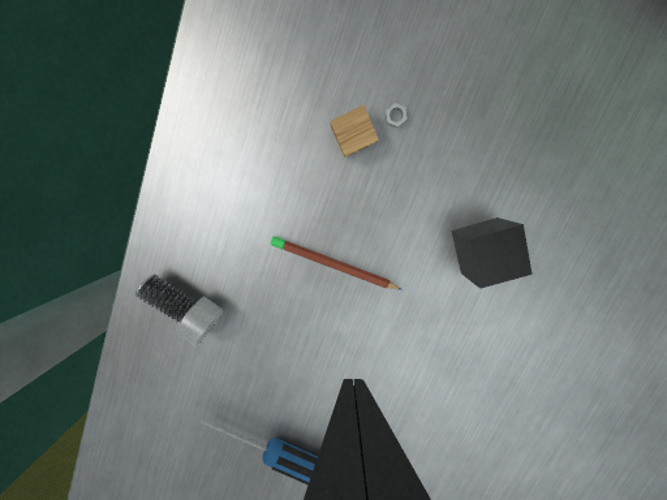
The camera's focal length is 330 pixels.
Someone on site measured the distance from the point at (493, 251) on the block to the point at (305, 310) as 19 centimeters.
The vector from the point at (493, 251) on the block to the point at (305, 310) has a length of 19 centimeters.
